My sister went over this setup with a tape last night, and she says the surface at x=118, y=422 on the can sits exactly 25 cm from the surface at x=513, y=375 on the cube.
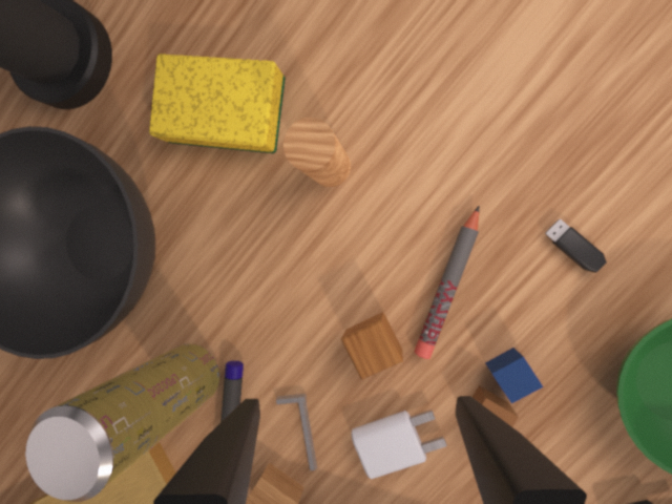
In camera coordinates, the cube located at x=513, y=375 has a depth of 27 cm.
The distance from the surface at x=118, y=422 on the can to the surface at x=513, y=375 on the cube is 25 cm.
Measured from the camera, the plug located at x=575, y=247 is 28 cm away.
